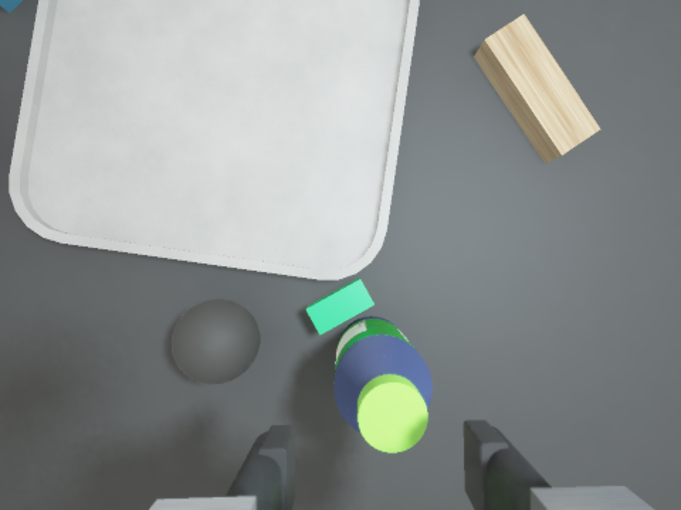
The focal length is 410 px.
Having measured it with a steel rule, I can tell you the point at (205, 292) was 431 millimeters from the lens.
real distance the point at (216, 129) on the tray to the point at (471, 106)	270 millimeters.
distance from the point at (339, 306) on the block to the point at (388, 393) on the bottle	155 millimeters.
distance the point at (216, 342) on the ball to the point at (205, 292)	92 millimeters.
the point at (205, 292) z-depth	431 millimeters.
